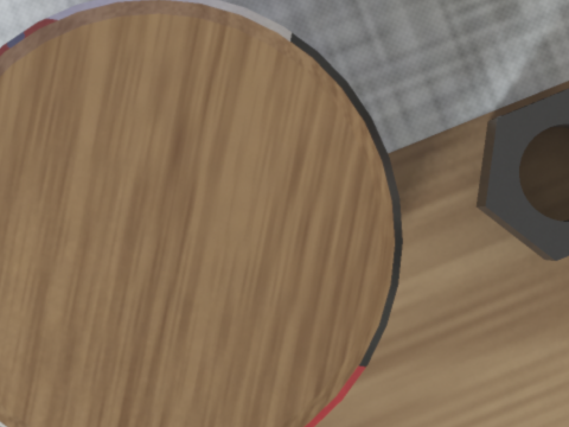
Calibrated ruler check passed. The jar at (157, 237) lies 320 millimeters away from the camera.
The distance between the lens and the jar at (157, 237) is 320 millimeters.
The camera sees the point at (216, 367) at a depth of 320 millimeters.
